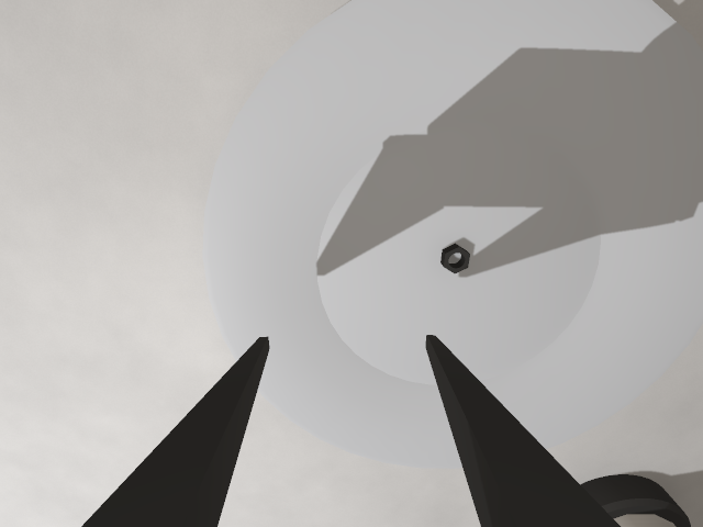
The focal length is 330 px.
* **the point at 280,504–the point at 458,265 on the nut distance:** 9 in.
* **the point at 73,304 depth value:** 7.7 in.
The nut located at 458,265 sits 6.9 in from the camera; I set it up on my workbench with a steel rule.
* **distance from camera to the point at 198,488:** 3.1 in.
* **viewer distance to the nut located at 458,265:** 6.9 in.
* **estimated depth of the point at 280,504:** 10 in.
